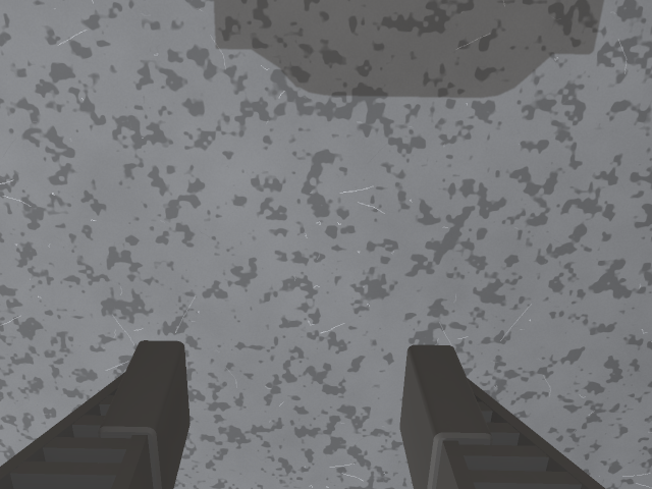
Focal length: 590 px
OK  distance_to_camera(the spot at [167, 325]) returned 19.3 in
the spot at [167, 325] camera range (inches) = 19.3
